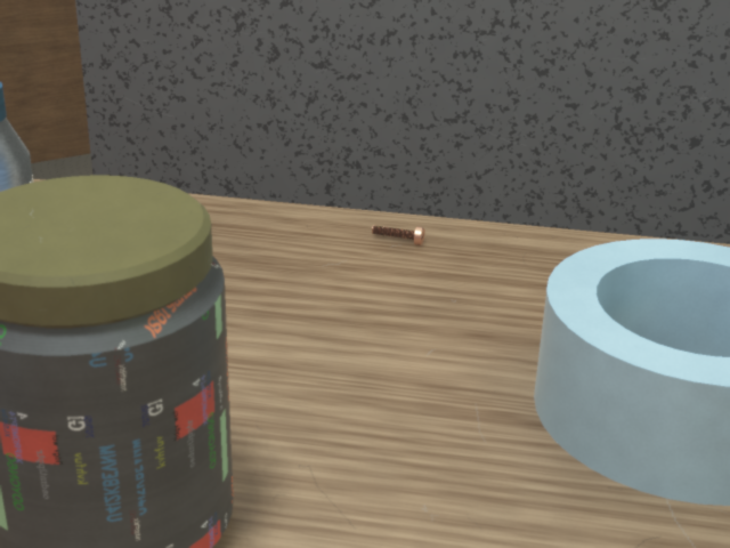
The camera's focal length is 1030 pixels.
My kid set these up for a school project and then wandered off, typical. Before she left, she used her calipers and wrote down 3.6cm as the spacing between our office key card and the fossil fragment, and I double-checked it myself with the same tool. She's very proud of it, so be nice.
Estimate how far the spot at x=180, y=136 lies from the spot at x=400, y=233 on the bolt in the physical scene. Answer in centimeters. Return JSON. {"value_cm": 46.2}
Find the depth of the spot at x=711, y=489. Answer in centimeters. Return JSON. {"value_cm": 35}
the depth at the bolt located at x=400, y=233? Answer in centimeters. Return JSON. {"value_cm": 53}
